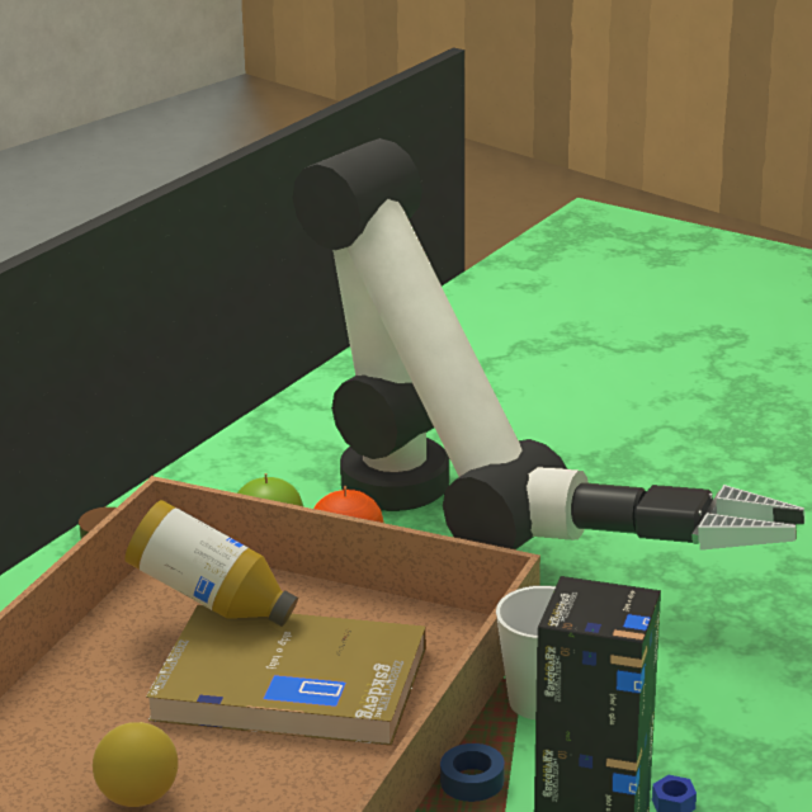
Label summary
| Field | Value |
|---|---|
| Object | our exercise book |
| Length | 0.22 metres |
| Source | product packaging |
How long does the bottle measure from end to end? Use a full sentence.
The span of the bottle along its longest direction is 0.15 metres.
